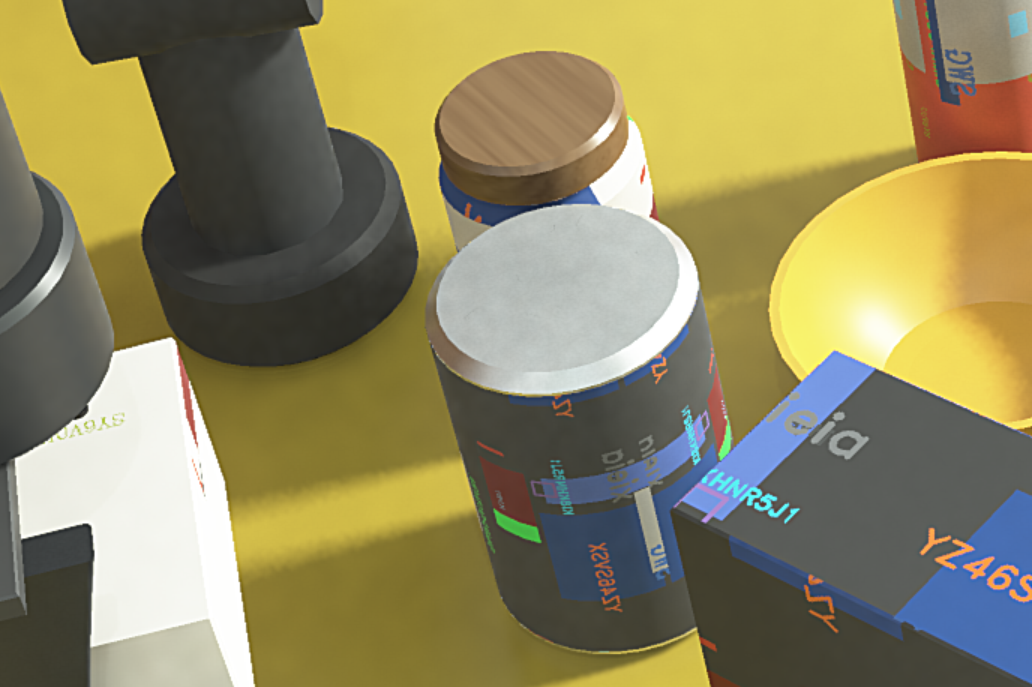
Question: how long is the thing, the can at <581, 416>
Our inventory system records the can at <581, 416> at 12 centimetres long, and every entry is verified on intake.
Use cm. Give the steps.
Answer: Actual size: about 12.0 cm (given)
Answer: 12.0 cm
